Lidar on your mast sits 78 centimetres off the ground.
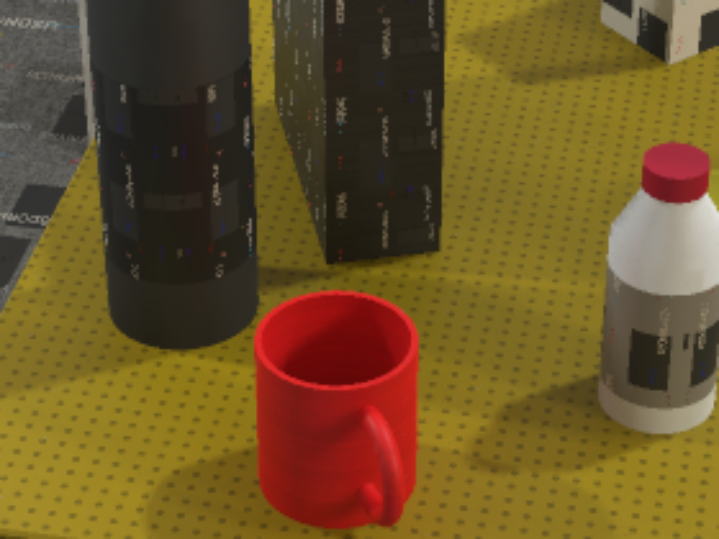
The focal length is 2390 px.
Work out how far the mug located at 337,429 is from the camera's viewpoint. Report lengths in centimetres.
About 103.9 cm from the camera.
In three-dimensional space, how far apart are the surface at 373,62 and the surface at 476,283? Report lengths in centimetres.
The distance is about 13.2 cm.
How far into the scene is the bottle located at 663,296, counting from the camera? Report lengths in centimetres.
I'd estimate 108 cm.
